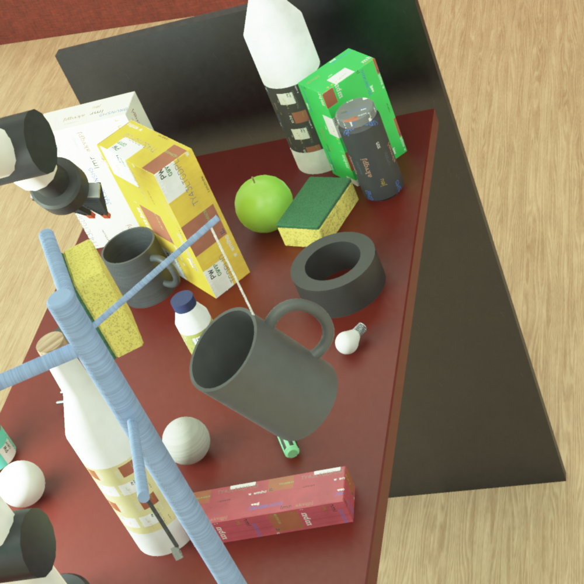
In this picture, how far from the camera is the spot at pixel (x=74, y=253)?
About 106.5 centimeters.

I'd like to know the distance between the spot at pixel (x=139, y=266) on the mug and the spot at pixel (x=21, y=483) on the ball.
About 36.5 centimeters.

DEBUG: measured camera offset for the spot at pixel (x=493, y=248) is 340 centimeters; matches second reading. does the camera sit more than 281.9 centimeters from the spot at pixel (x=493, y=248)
Yep.

